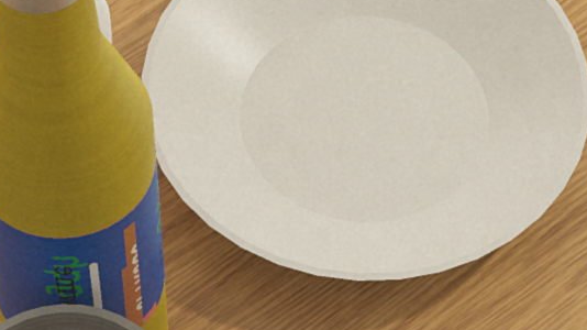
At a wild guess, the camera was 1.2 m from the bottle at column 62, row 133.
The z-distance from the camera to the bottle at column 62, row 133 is 0.726 m.
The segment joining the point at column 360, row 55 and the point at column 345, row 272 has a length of 0.113 m.
